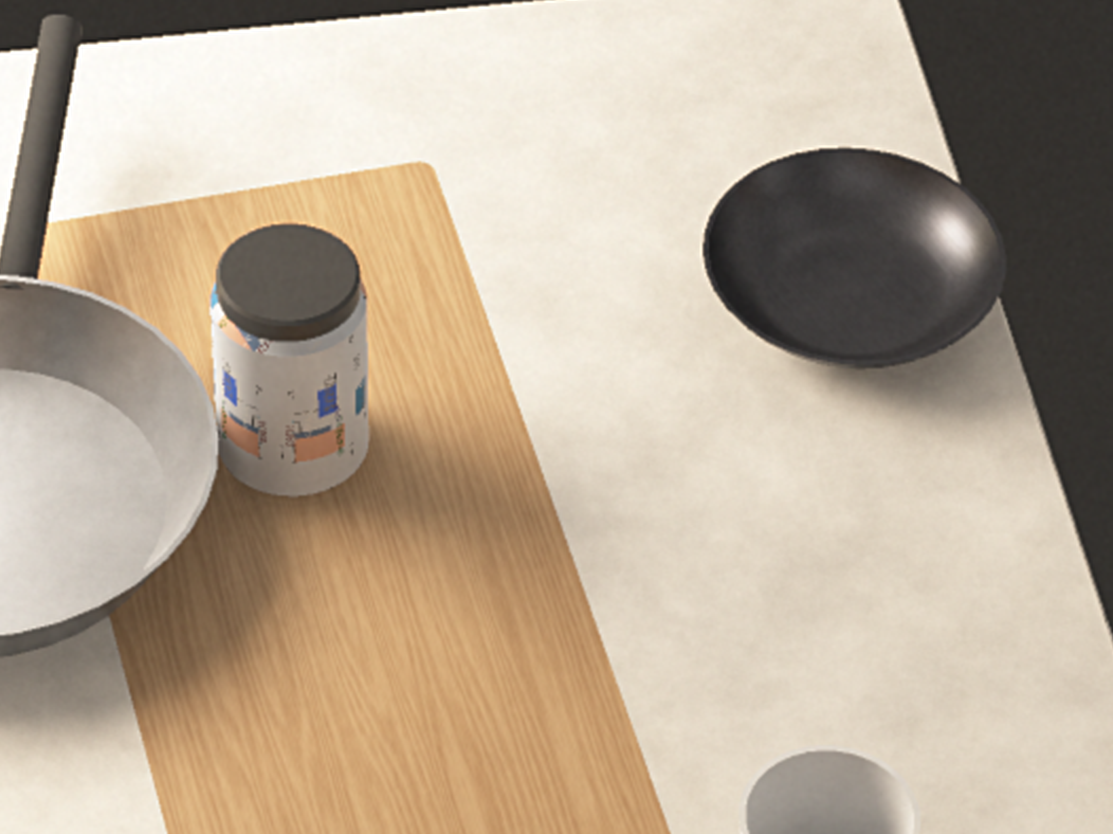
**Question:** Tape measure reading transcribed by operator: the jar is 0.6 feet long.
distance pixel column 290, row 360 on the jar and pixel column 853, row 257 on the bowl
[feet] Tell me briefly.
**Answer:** 1.5 feet

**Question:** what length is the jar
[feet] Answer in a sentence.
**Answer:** The stated value is 0.6 feet.

